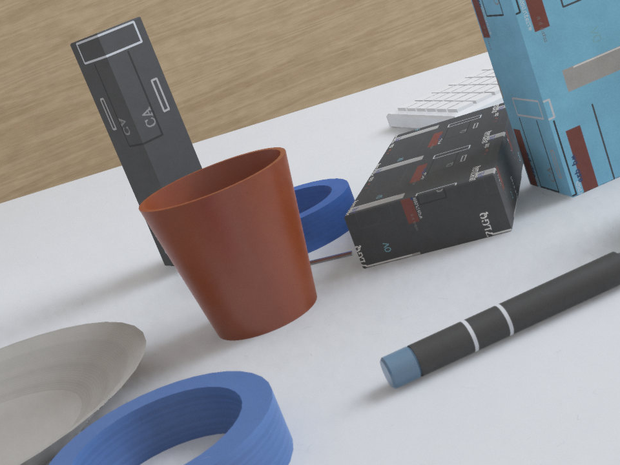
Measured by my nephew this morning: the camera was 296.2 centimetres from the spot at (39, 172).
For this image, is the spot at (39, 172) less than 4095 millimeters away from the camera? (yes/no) Yes.
